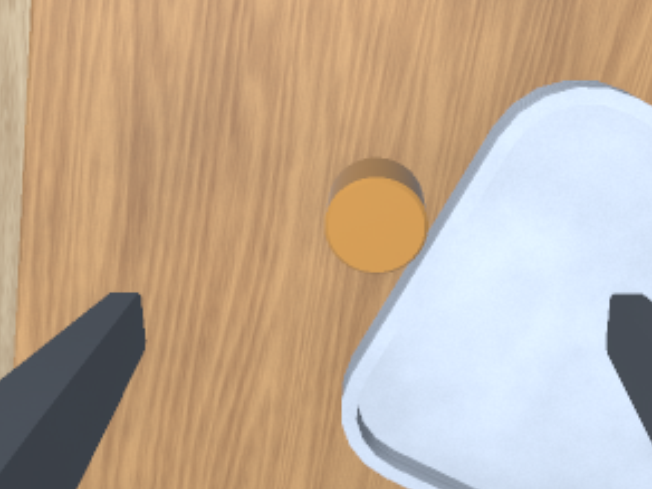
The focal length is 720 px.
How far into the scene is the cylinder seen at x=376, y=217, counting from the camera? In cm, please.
21.1cm
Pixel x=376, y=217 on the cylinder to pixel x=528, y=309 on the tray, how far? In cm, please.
6.7cm
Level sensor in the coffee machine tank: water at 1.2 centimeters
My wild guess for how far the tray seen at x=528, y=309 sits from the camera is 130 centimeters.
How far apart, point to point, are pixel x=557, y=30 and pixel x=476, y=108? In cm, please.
3.4cm
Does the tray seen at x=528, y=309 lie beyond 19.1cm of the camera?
yes
